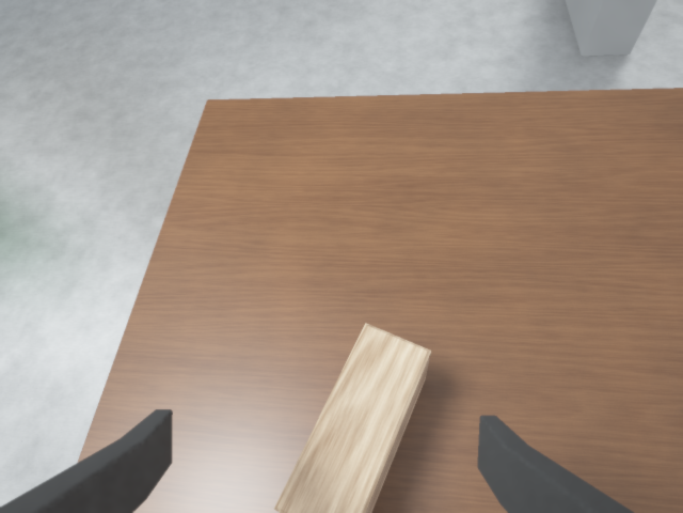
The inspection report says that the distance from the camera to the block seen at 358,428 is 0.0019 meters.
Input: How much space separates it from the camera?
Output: It looks closer to 0.184 meters, so I'd double-check that 0.0019 meters.
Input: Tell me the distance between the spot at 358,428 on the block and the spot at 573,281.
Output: Around 0.162 meters.
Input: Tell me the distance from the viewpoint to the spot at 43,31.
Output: Around 1.697 meters.
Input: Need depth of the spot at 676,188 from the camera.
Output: Around 0.286 meters.
